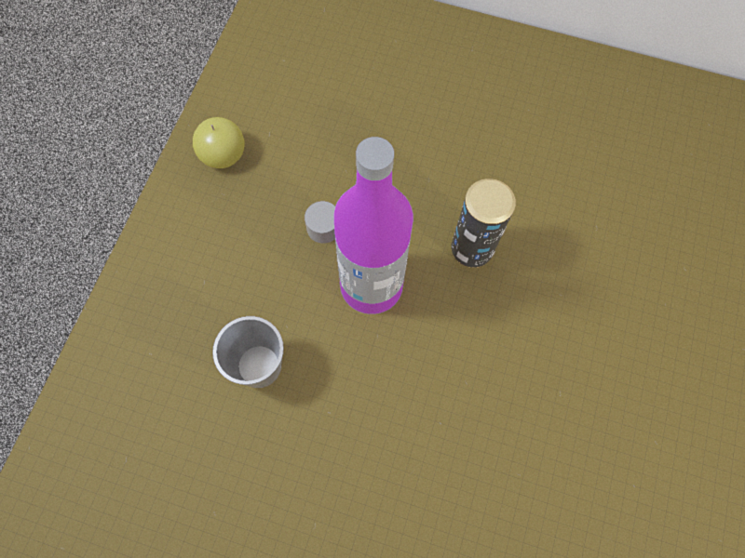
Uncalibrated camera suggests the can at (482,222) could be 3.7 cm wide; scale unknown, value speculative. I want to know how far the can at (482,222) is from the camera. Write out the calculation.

Real size ≈ 5.1 cm
Endpoints: (460, 214), (503, 232)
Apparent size = √((503 - 460)² + (232 - 214)²) = 47 px
Focal length ≈ 660 px
Distance = focal length · real size / apparent size = 660 · 5.1 / 47 = 71.6 cm
